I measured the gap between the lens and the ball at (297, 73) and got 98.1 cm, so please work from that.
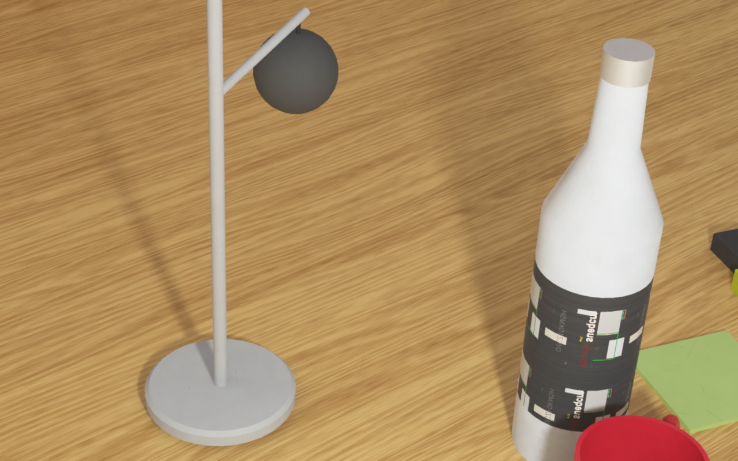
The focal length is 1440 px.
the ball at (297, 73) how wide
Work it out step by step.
Depth ≈ 98.1 cm (from the question)
Endpoints: (268, 104), (330, 46)
Size in pixels = sqrt((330 - 268)^2 + (104 - 46)^2) = 85 px
Actual size = depth * size in pixels / focal length = 98.1 * 85 / 1440 = 5.8 cm
